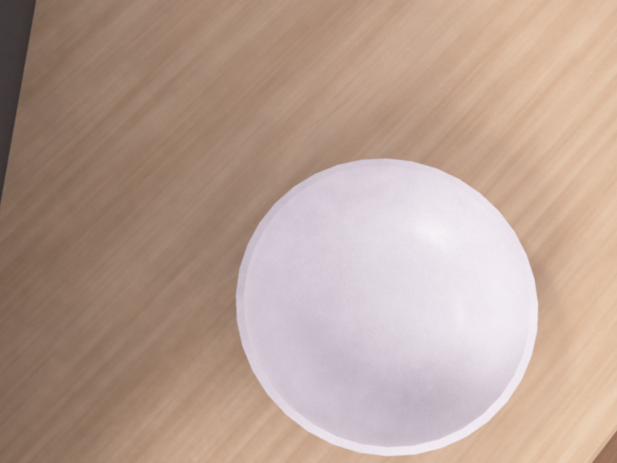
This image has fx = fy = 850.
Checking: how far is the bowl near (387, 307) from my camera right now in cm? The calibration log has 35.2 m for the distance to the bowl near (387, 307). About 35.2 cm, going by the photo. Is 35.2 m a typo?
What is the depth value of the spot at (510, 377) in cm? About 31.8 cm from the camera.
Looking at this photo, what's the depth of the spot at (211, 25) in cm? Its depth is about 39.2 cm.
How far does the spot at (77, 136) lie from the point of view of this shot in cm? The camera is 37.3 cm from the spot at (77, 136).
